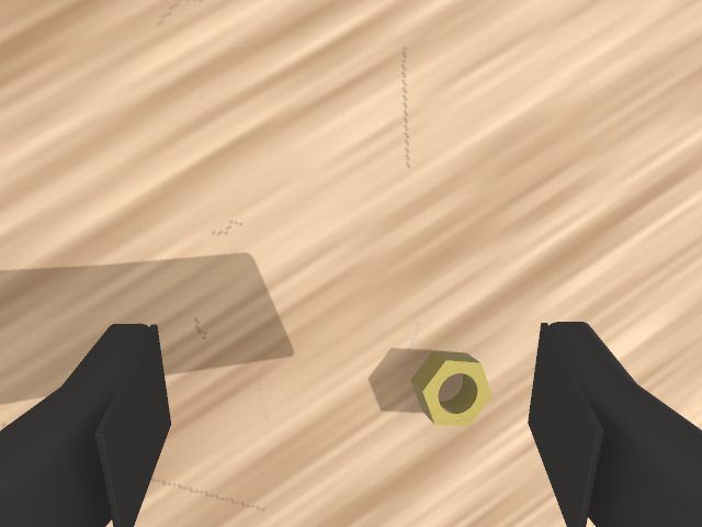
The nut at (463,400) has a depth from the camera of 17 centimeters.
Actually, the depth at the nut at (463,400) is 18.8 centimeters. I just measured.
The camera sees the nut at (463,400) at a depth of 18.8 centimeters.
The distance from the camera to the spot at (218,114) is 16.3 centimeters.
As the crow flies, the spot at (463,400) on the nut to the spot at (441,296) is 2.9 centimeters.
